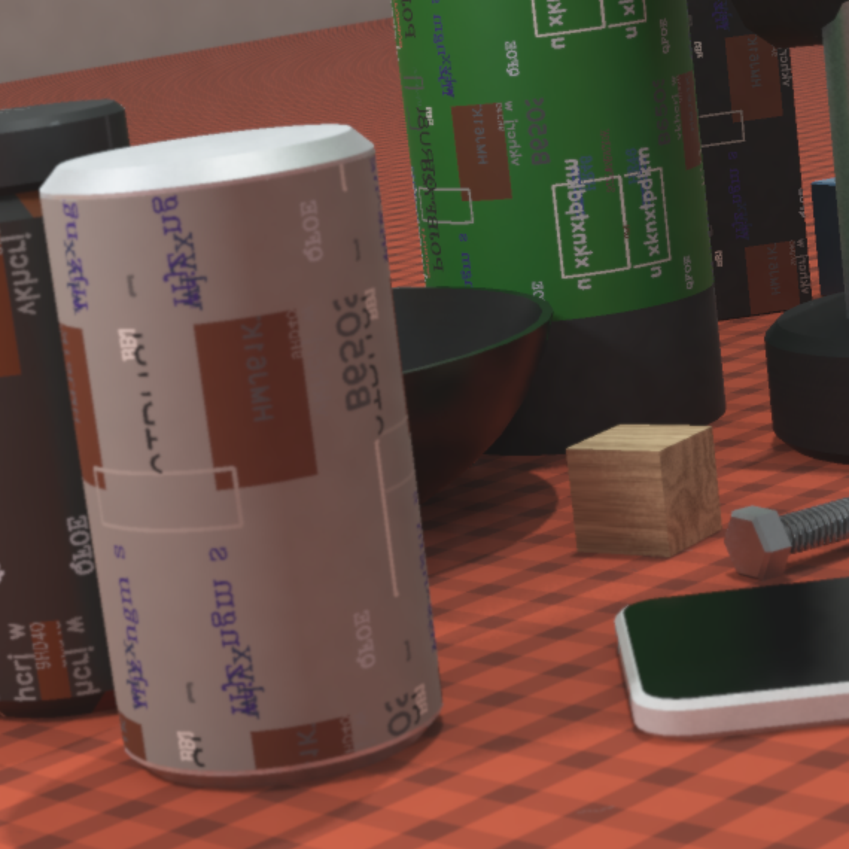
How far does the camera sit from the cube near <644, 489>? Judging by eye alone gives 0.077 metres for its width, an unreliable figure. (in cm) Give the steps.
True size ≈ 3.7 cm
Edges: (572, 498), (717, 483)
Size in pixels = √((717 - 572)² + (498 - 483)²) = 146 px
Focal length ≈ 2550 px
Distance from the camera = focal length · true size / size in pixels = 2550 · 3.7 / 146 = 64.6 cm
